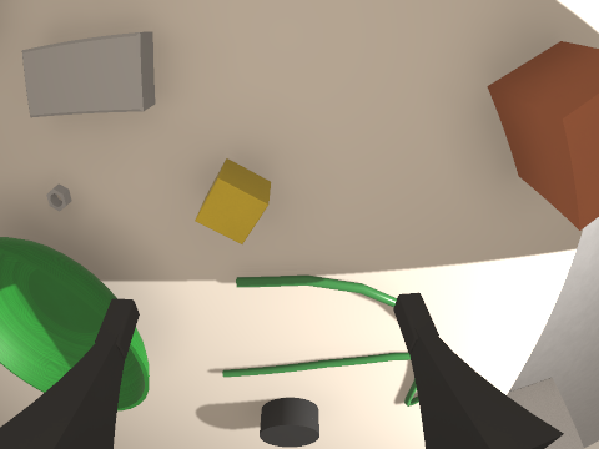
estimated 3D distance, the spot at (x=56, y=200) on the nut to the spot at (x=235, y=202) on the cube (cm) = 11.4
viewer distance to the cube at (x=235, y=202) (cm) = 14.4
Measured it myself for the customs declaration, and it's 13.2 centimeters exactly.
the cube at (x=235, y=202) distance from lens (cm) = 13.2
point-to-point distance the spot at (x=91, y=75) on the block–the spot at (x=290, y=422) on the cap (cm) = 24.9
